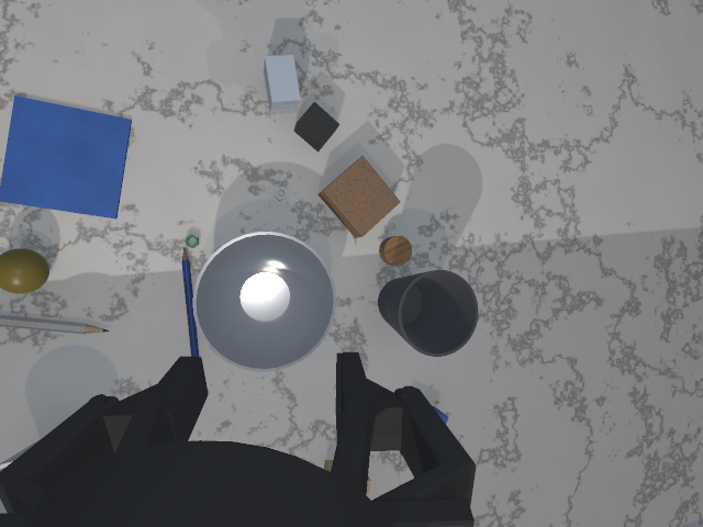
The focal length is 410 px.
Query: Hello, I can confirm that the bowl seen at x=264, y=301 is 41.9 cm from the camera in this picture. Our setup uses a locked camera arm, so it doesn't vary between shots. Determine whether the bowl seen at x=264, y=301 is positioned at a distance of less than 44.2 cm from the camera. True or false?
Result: true
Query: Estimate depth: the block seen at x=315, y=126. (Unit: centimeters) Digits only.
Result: 40.5
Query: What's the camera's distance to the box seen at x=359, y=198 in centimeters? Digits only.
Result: 41.3
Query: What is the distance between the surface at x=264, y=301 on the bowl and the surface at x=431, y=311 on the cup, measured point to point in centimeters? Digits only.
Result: 17.7
